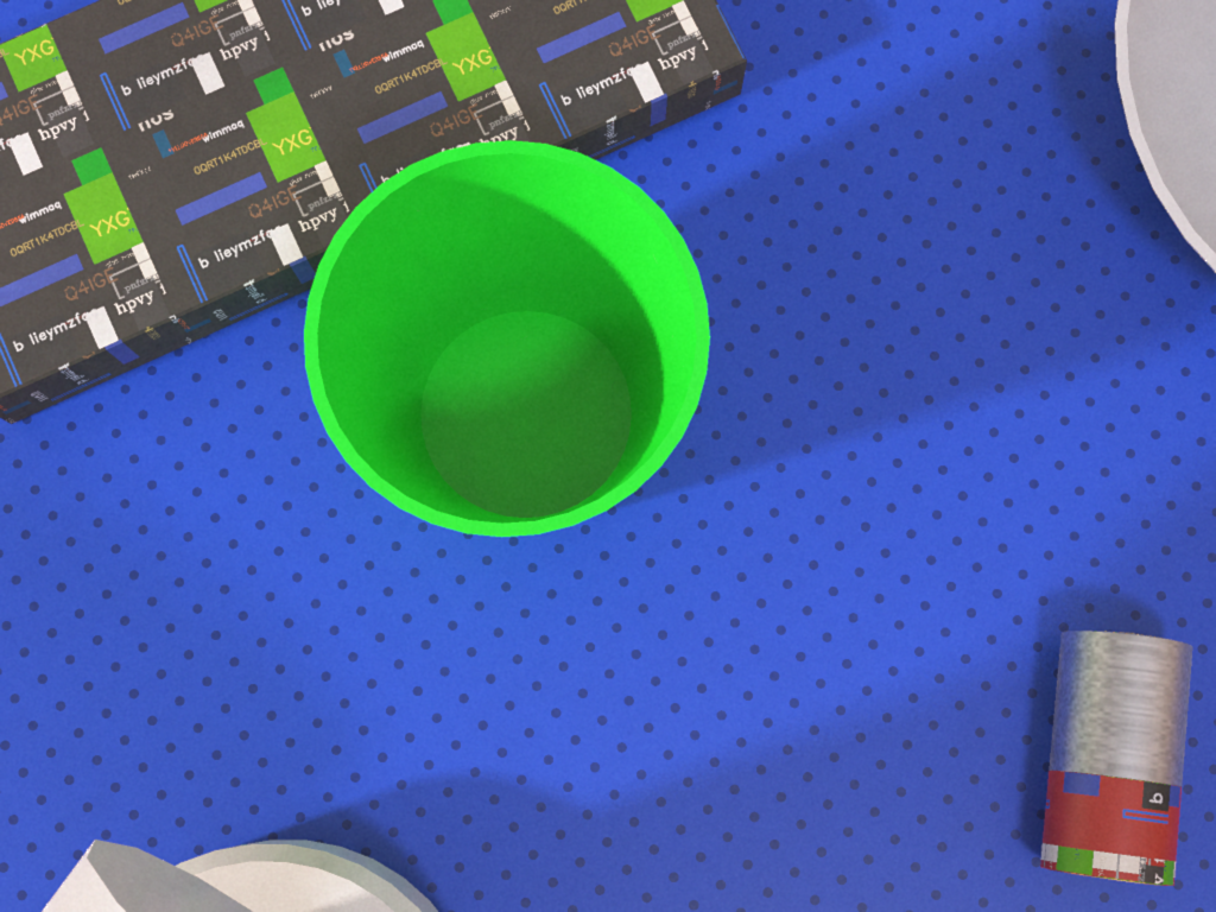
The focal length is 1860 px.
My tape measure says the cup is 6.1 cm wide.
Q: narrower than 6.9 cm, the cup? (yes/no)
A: Yes.
